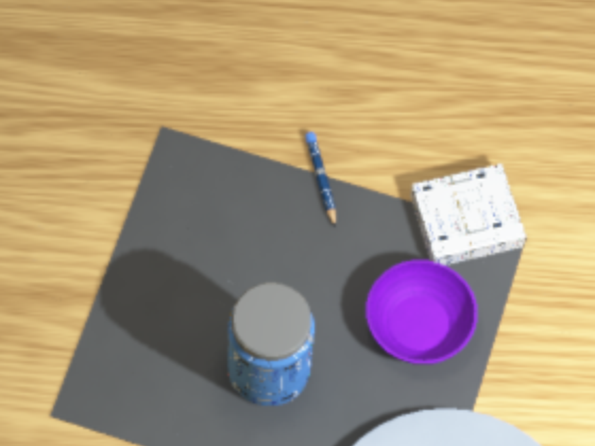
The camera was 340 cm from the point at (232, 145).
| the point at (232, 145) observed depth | 340 cm. |
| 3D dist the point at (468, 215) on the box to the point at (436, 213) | 4 cm. |
